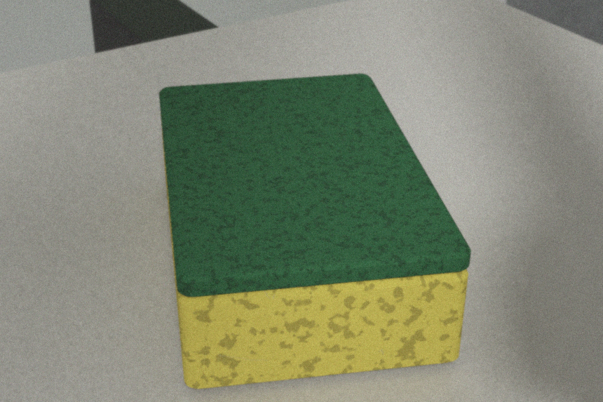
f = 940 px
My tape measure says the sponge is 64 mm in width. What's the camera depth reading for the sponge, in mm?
About 210 mm
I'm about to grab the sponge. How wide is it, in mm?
64 mm
